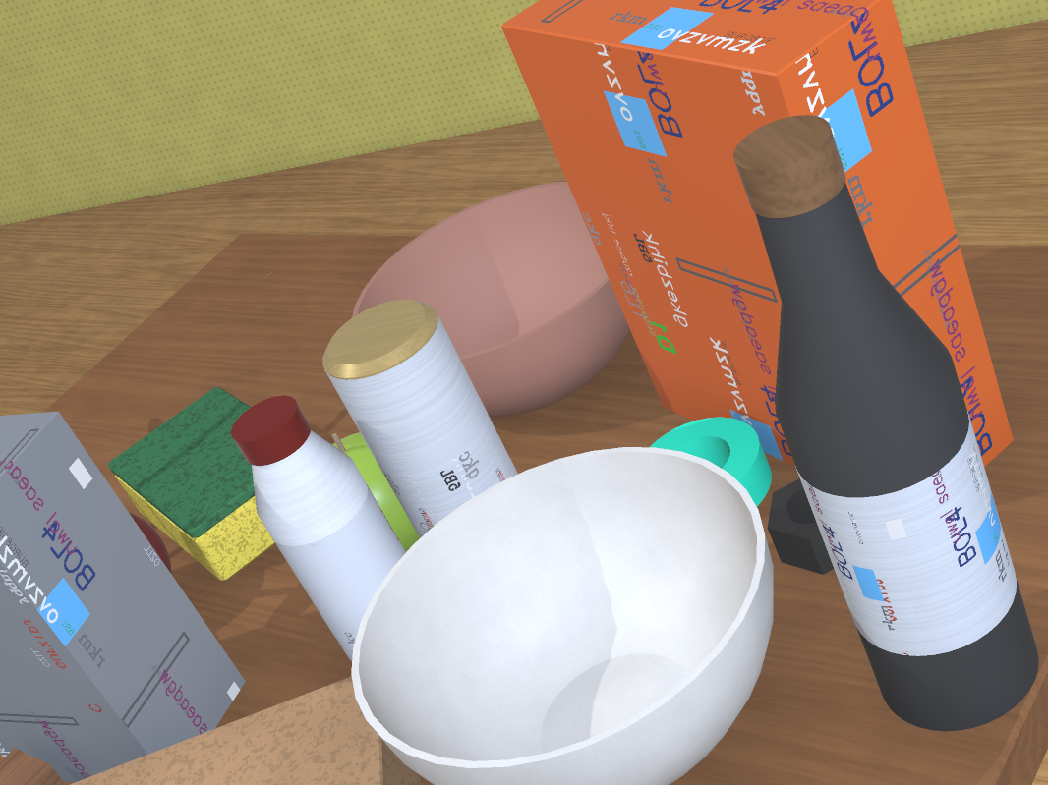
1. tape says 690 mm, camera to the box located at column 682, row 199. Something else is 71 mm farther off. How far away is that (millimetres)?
761 mm
